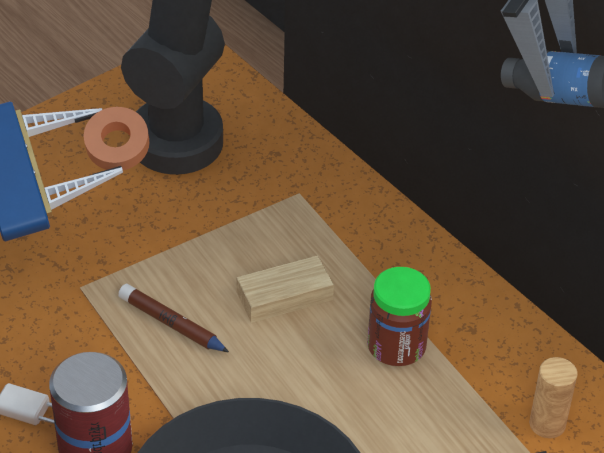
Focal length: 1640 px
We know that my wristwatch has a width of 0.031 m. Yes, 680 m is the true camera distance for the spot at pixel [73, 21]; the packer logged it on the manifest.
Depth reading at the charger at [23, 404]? Approx. 1.65 m.
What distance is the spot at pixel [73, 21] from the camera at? It looks closer to 3.23 m, so I'd double-check that 680 m.
